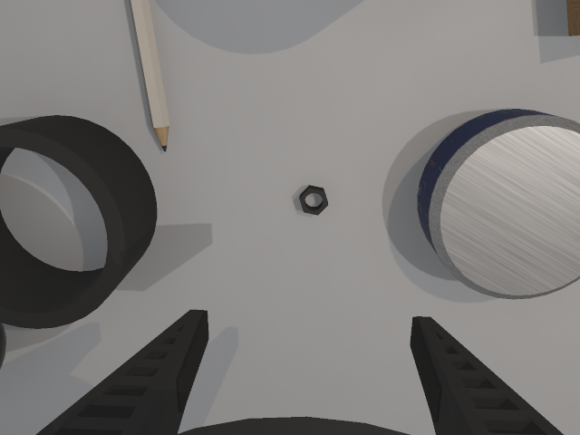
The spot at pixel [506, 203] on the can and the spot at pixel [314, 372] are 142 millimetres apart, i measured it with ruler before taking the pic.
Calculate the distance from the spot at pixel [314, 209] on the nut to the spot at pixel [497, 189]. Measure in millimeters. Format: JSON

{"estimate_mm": 86}

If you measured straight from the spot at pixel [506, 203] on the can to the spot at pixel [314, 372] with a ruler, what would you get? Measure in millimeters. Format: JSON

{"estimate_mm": 142}

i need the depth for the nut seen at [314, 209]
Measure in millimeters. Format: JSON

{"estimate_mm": 256}

